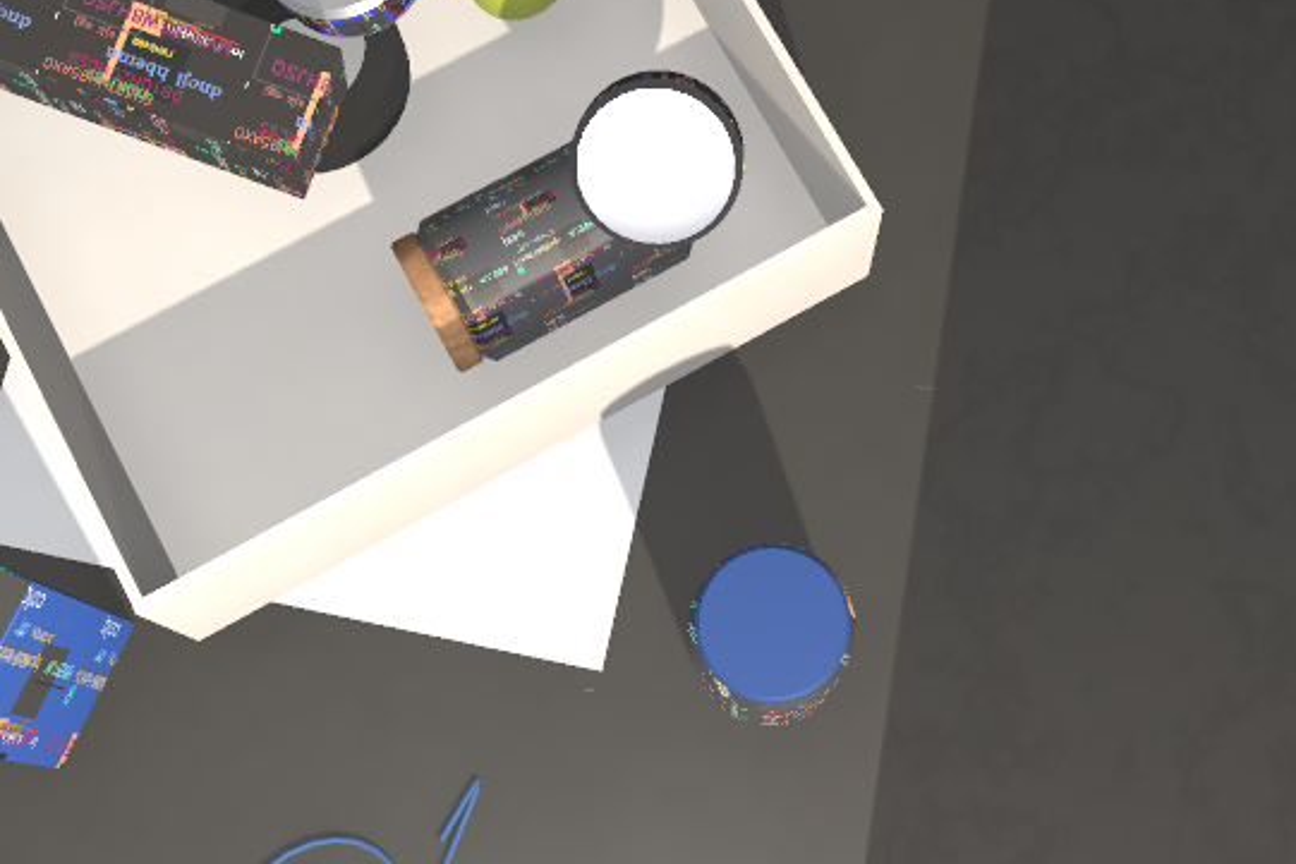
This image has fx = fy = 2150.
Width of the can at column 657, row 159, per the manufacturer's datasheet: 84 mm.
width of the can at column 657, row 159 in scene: 84 mm
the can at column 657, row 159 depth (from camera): 1049 mm
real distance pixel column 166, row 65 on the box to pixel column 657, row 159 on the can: 240 mm
